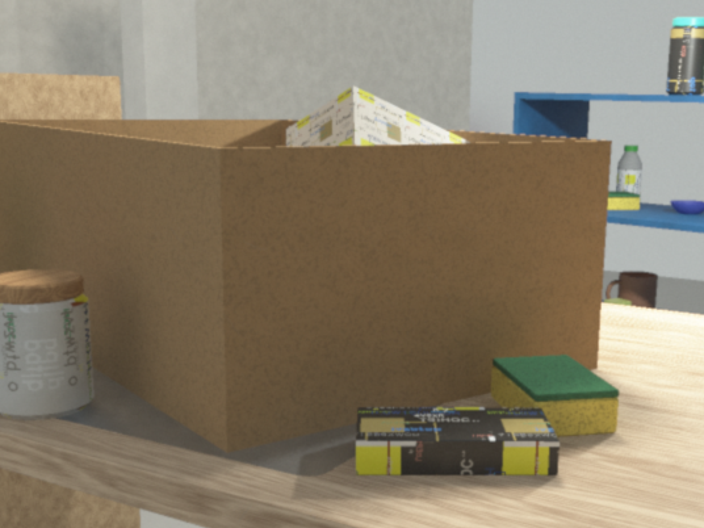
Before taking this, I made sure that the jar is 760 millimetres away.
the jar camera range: 760 millimetres
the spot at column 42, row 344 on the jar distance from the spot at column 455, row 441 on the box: 336 millimetres
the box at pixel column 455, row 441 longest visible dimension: 141 millimetres
